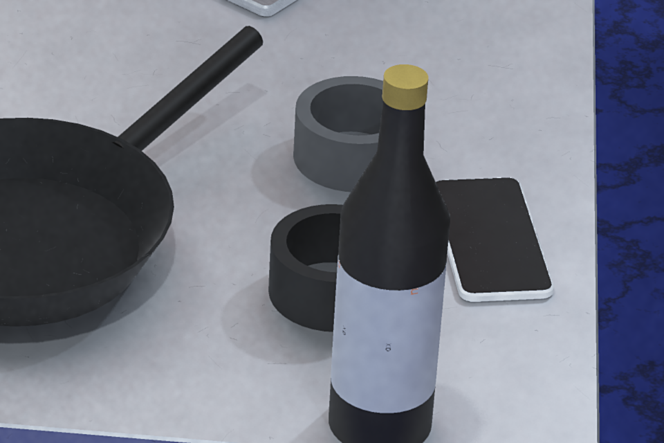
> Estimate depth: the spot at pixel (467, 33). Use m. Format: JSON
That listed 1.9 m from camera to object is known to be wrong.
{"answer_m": 2.44}
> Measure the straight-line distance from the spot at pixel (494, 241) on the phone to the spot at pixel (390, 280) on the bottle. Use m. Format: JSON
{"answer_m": 0.31}
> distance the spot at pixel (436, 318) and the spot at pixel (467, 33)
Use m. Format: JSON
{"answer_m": 0.57}
